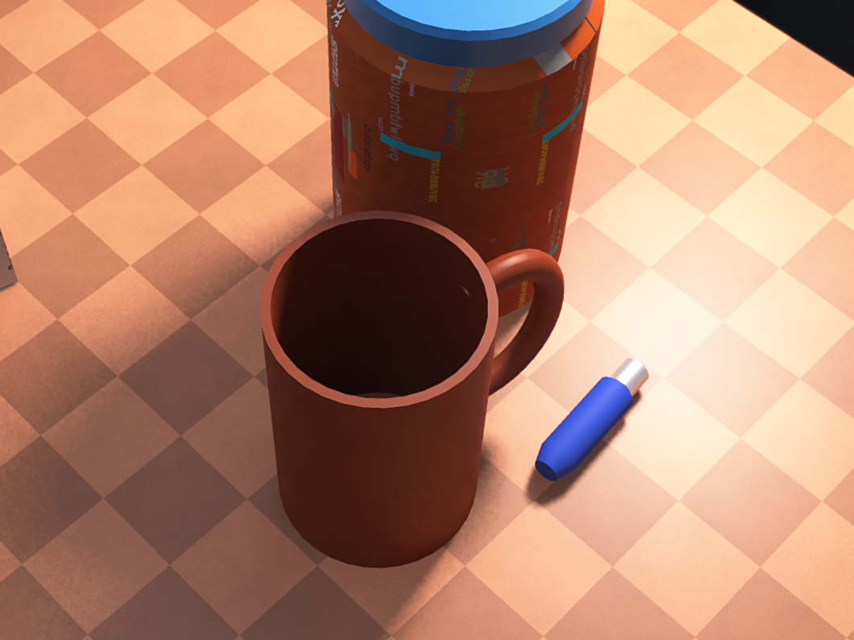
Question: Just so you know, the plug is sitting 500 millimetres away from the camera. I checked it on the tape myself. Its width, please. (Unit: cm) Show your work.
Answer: Depth: about 50.0 cm, as given
Opposite edges: (577, 405), (607, 433)
Size in the image = sqrt((607 - 577)^2 + (433 - 405)^2) = 41 px
Focal length: about 1500 px
Actual size = depth * size in the image / focal length = 50.0 * 41 / 1500 = 1.4 cm
